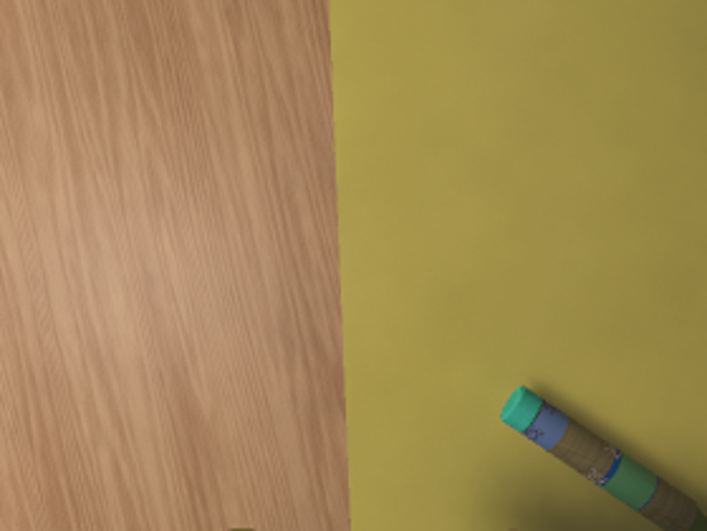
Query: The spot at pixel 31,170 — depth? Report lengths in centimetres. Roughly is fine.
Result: 24
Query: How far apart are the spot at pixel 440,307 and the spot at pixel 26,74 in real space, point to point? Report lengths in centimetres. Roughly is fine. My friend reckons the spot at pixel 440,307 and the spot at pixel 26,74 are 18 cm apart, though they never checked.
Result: 19
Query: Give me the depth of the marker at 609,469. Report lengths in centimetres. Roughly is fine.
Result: 18
